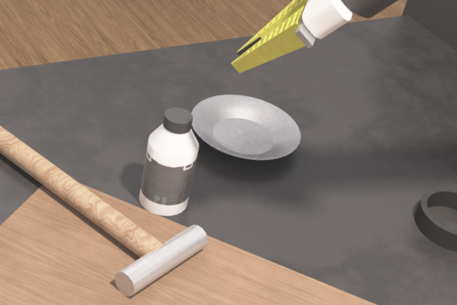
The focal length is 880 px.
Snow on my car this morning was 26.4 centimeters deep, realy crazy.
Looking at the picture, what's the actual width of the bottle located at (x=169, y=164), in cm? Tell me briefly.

5.3 centimeters wide.

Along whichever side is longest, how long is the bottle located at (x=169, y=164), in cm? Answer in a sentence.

That's around 12.3 centimeters.

